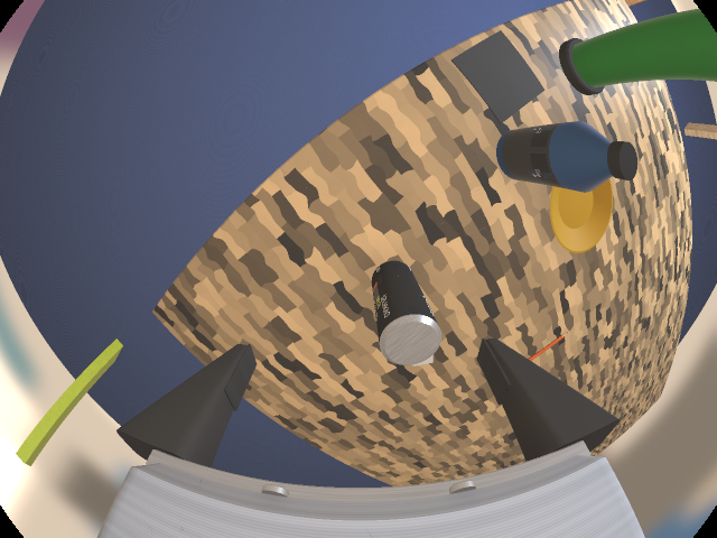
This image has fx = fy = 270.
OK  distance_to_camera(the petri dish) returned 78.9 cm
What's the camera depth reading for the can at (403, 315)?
Close to 20.5 cm.
